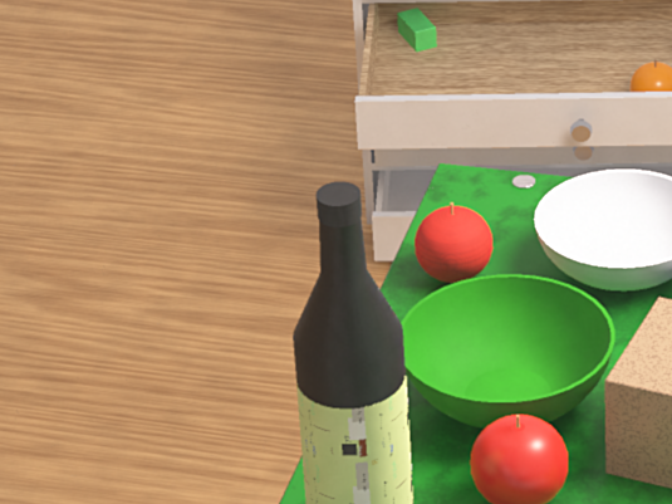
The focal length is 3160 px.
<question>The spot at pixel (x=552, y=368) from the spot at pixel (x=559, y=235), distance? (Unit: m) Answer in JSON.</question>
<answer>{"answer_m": 0.17}</answer>
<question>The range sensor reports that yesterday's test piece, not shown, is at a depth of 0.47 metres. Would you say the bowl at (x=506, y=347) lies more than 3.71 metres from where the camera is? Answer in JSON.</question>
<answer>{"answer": false}</answer>
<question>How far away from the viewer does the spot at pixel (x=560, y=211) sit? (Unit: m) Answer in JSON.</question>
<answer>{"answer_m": 2.57}</answer>
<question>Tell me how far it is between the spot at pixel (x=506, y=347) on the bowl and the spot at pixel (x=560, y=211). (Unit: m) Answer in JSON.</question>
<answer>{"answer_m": 0.17}</answer>
